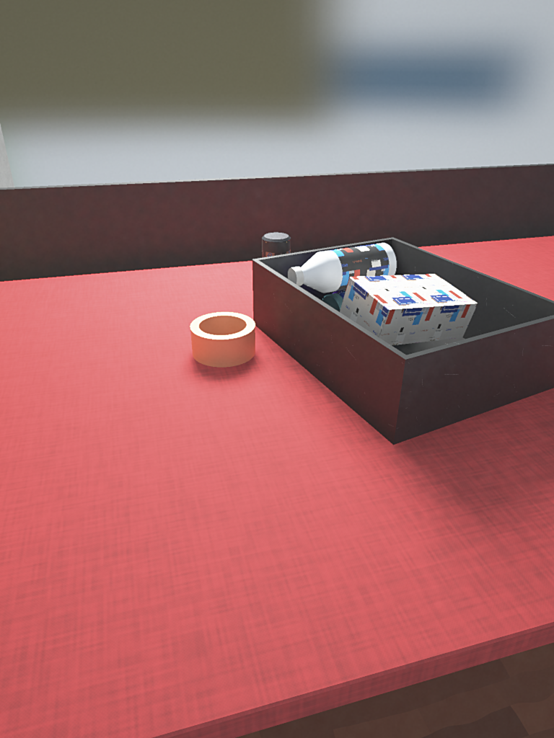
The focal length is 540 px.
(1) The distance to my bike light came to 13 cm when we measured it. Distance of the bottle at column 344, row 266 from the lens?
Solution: 85.6 cm
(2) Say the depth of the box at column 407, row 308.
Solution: 71.2 cm
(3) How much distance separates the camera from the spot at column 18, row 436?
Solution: 67.1 cm
